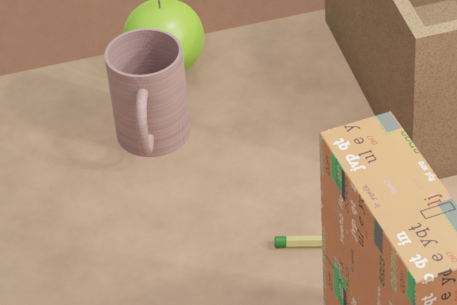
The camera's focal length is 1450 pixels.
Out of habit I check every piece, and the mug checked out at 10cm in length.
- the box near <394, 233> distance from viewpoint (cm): 81.7
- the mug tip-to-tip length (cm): 10
